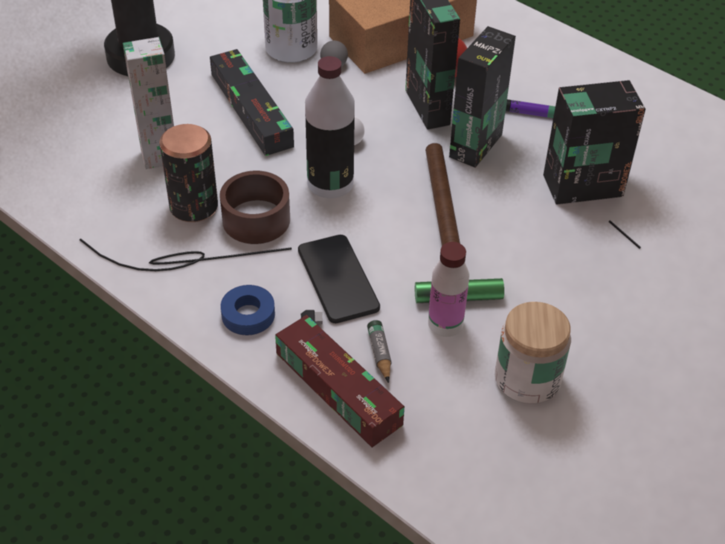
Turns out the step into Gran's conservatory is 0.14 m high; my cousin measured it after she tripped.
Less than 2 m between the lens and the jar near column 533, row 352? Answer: yep
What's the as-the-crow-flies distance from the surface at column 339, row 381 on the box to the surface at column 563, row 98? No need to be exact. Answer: 0.5 m
